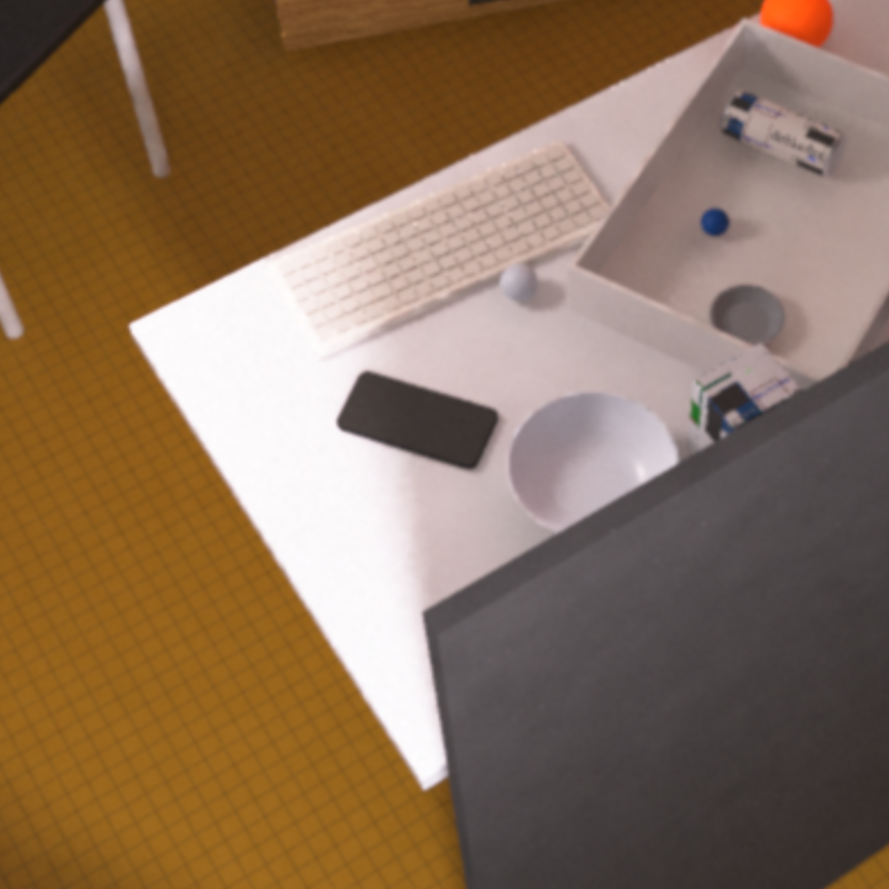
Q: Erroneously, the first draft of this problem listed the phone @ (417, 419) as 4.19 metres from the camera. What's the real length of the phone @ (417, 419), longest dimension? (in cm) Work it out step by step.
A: Distance ≈ 191.1 cm
Opposite edges: (345, 397), (487, 441)
Size in pixels = √((487 − 345)² + (441 − 397)²) = 149 px
Focal length ≈ 1900 px
Real size = distance × size in pixels ÷ focal length = 191.1 × 149 ÷ 1900 = 15.0 cm
